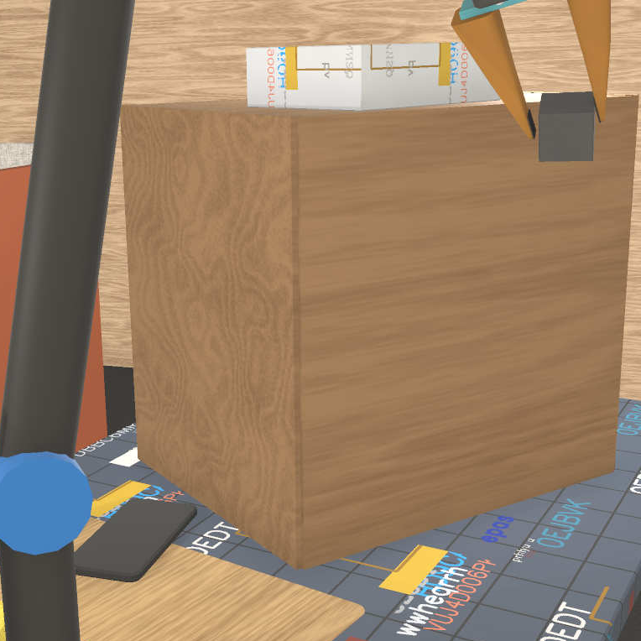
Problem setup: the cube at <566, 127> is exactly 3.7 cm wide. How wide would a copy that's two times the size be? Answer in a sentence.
That comes to 7.4 cm.

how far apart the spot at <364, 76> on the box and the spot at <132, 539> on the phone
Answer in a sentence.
It comes to 44.7 cm.

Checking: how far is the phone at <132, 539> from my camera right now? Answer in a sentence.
The camera is 95.3 cm from the phone at <132, 539>.

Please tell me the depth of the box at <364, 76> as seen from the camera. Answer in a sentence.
The depth is 86.3 cm.

